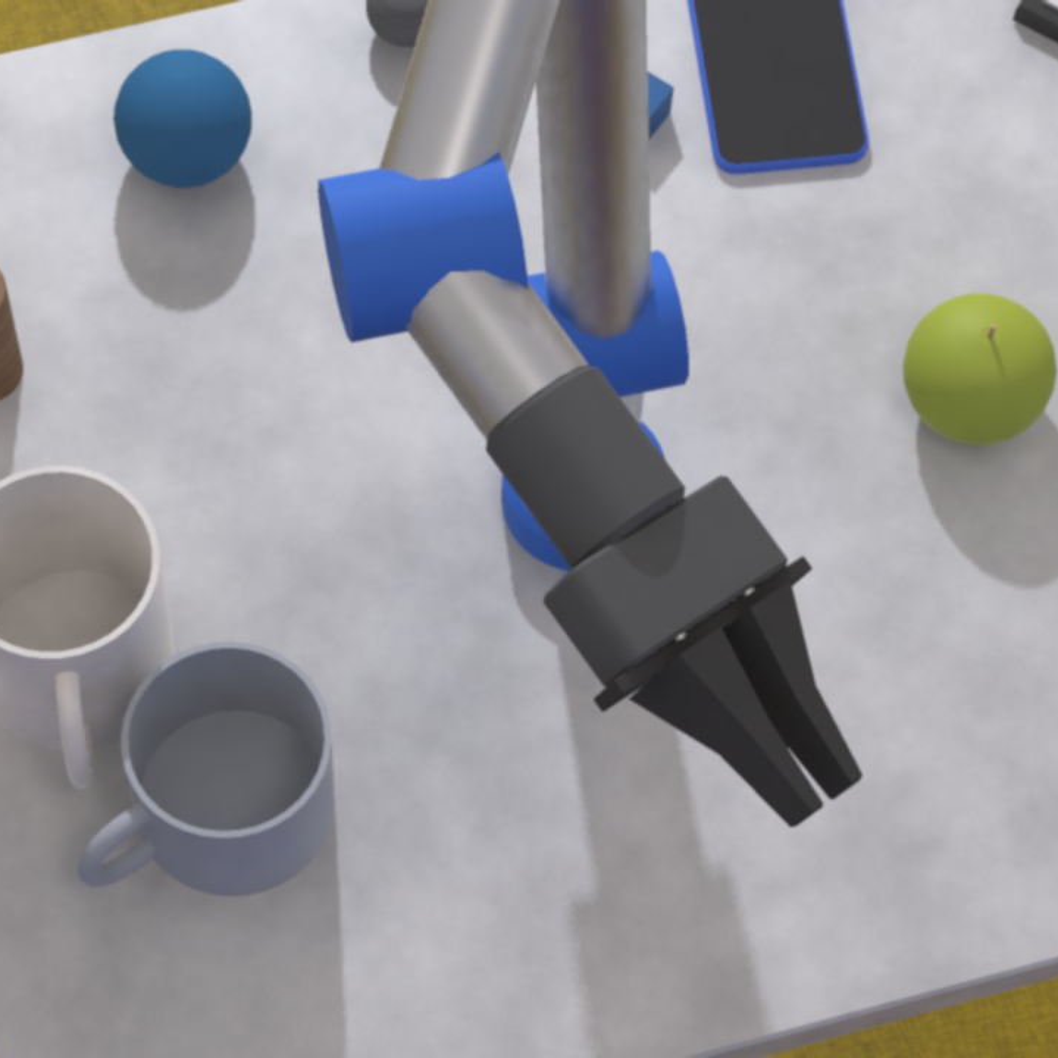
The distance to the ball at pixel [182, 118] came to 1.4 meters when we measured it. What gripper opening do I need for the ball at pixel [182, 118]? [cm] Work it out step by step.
Depth = 140.0 cm (from the question)
Opposite edges: (134, 69), (232, 167)
Size in pixels = √((232 - 134)² + (167 - 69)²) = 139 px
Focal length ≈ 3550 px
Real size = depth × size in pixels / focal length = 140.0 × 139 / 3550 = 5.5 cm
